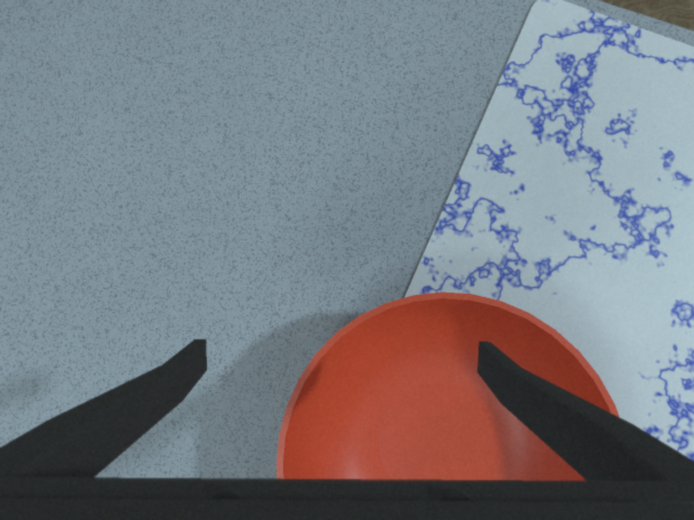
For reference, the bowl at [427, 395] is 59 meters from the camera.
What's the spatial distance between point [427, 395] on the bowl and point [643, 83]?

0.216 meters

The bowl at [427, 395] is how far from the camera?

Roughly 0.249 meters. The 59 meters figure must have the wrong number or unit.

